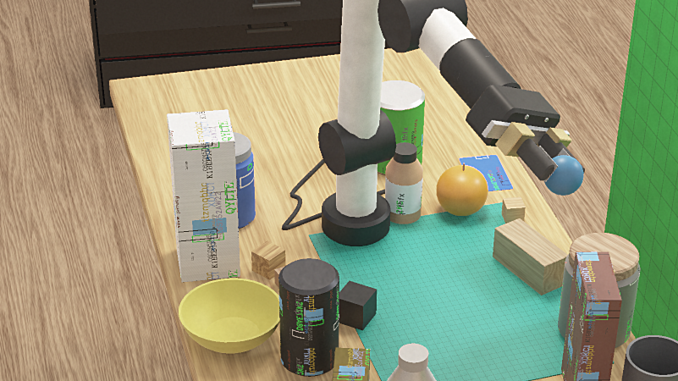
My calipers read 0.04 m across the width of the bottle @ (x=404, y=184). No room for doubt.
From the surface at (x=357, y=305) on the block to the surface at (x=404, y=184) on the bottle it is 0.2 m.
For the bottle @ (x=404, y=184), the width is 0.04 m.
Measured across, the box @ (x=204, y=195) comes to 0.06 m.
